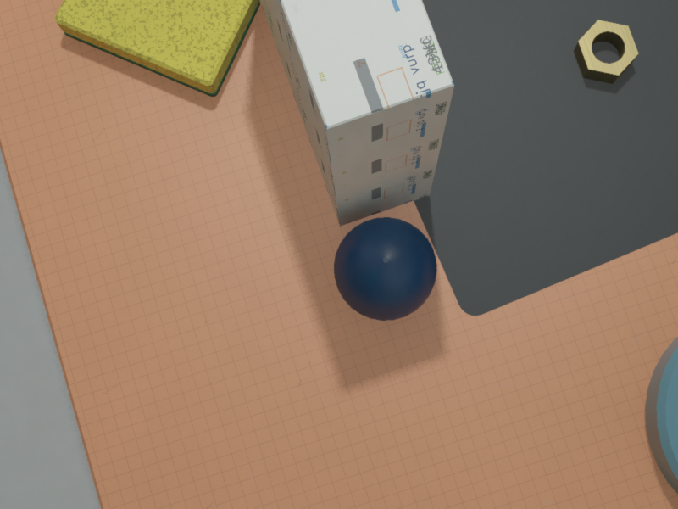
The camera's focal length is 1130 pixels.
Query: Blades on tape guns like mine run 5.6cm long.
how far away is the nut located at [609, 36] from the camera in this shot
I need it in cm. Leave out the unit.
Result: 69.6
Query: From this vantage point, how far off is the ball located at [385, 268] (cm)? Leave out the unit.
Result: 62.6
